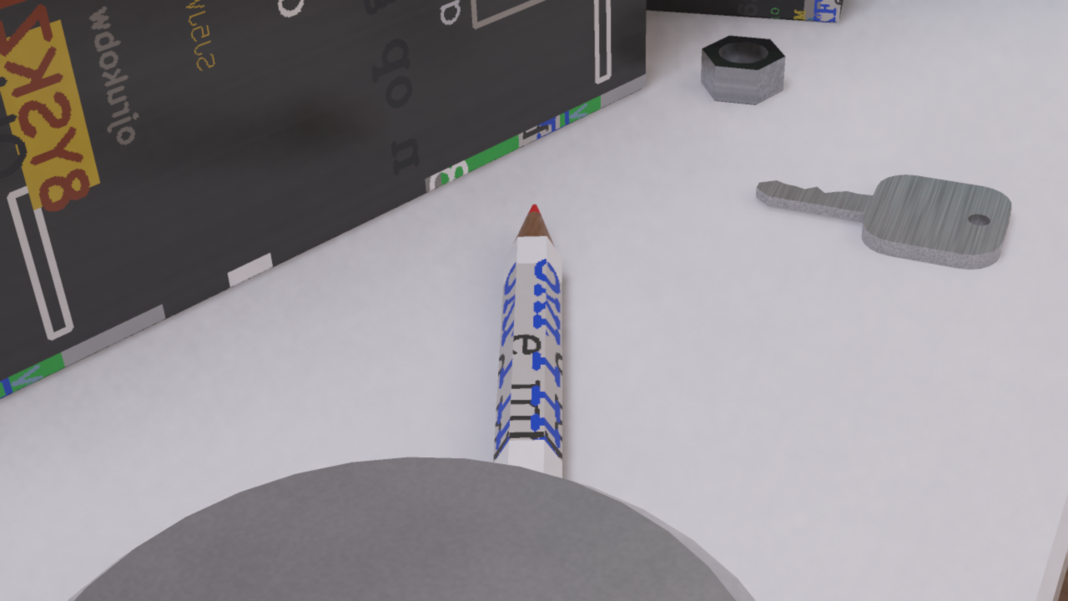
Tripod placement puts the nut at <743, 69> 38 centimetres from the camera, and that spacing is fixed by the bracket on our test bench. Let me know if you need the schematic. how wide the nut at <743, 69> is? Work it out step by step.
Depth = 38.0 cm (from the question)
Edge pixels: (701, 66), (783, 73)
Apparent size = sqrt((783 - 701)^2 + (73 - 66)^2) = 82 px
Focal length: about 1440 px
Actual size = depth * apparent size / focal length = 38.0 * 82 / 1440 = 2.2 cm
